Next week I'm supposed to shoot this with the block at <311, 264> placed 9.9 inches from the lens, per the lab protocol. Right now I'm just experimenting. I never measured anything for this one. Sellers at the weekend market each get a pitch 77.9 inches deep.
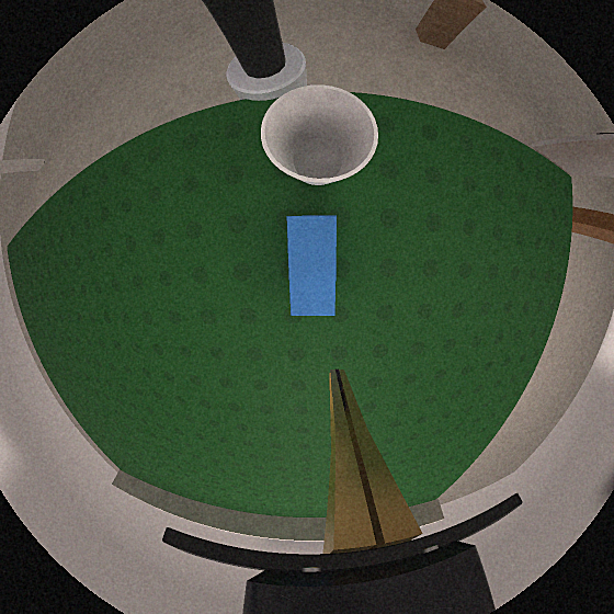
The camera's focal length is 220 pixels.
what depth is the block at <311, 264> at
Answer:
Approximately 7.6 inches
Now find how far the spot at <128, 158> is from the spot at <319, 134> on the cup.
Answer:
Approximately 10.2 inches
